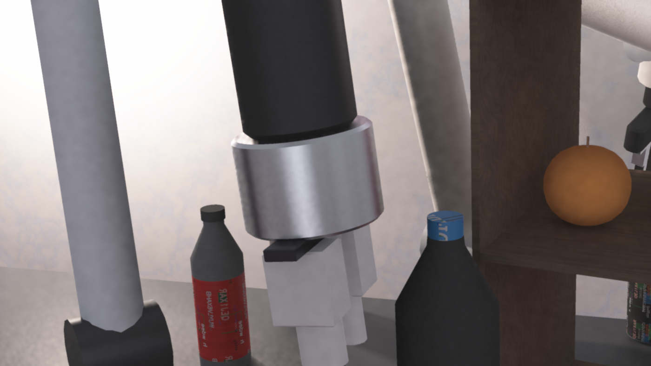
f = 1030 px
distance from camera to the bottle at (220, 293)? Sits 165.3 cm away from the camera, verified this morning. 165.3 cm
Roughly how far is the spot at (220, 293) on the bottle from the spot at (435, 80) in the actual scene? 48.3 cm
